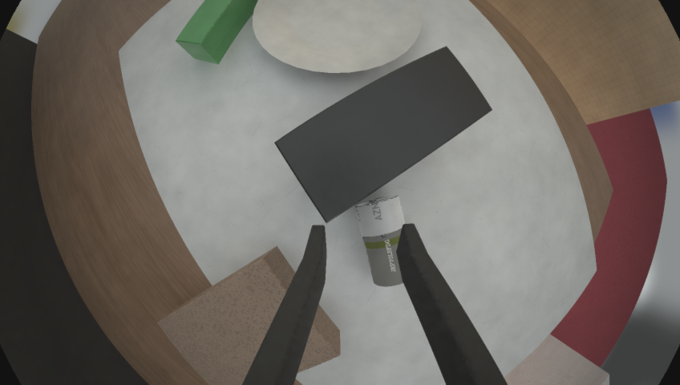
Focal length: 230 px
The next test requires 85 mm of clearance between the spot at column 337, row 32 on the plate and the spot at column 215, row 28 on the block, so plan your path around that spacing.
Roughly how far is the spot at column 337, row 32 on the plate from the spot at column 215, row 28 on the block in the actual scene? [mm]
112
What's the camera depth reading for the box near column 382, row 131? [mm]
99
